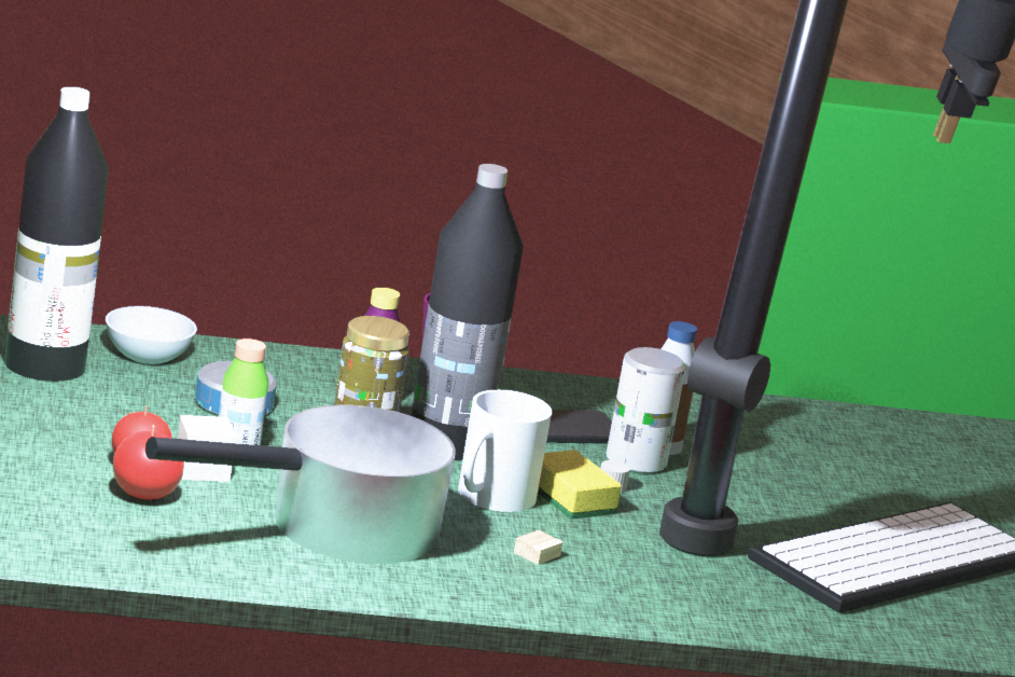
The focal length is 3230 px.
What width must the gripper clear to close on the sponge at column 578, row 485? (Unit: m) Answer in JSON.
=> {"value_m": 0.09}
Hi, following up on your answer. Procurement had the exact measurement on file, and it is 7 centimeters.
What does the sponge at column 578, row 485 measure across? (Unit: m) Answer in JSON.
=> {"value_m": 0.07}
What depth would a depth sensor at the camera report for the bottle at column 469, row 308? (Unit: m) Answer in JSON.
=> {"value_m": 2.63}
